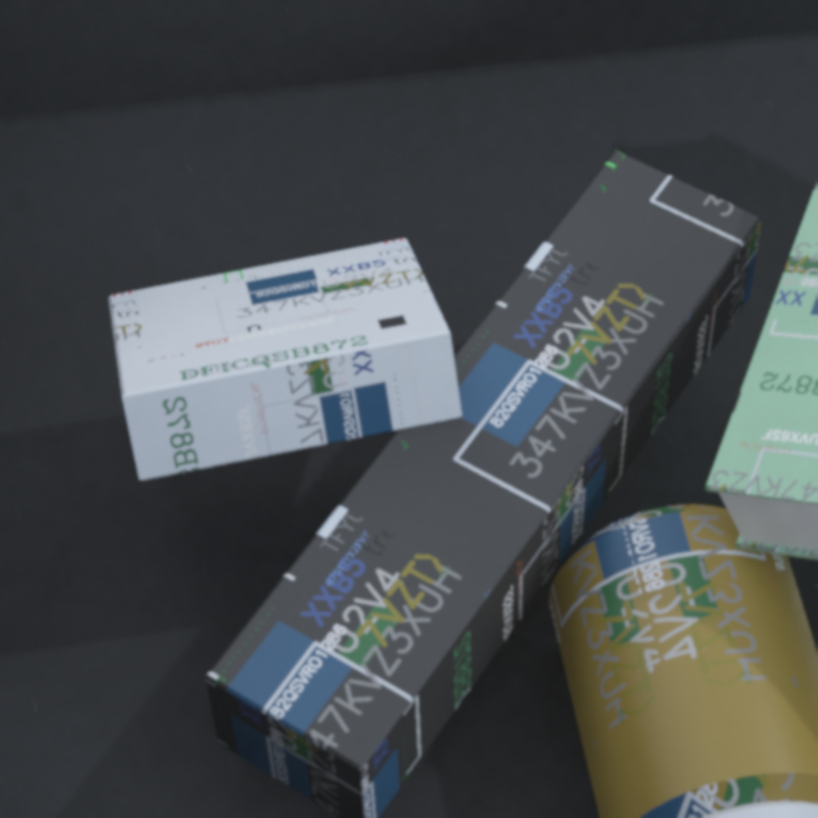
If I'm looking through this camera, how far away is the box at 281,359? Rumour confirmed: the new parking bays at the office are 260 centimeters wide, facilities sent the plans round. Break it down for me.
Real span ≈ 8.3 cm
Opposite edges: (122, 388), (444, 325)
Span in pixels = √((444 - 122)² + (388 - 325)²) = 328 px
Focal length ≈ 2450 px
Distance from the camera = focal length × real span / span in pixels = 2450 × 8.3 / 328 = 62.0 cm
